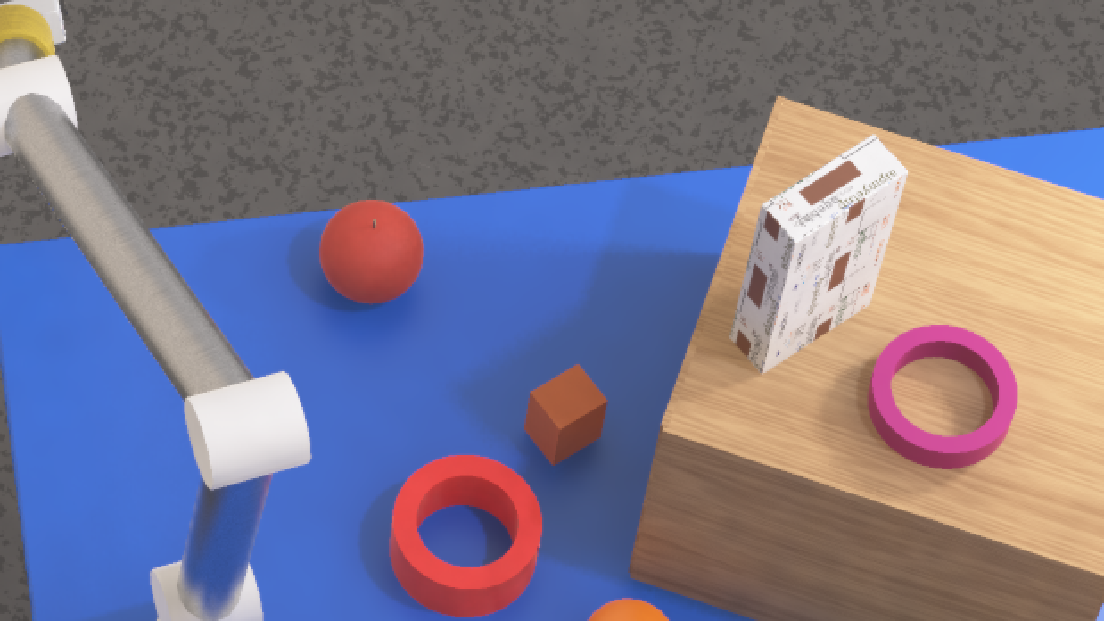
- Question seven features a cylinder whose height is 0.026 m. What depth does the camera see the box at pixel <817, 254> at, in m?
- 3.1 m.
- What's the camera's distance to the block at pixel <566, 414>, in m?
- 3.4 m.
